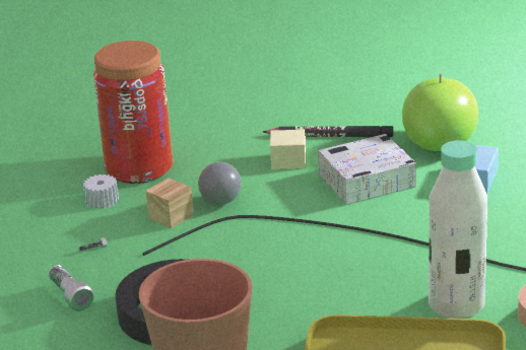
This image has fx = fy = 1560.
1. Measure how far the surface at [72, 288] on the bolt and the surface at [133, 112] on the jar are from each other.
~0.23 m.
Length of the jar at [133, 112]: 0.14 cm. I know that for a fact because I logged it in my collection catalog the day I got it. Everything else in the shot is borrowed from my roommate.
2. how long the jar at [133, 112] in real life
Roughly 0.14 m. The 0.14 cm figure must have the wrong number or unit.
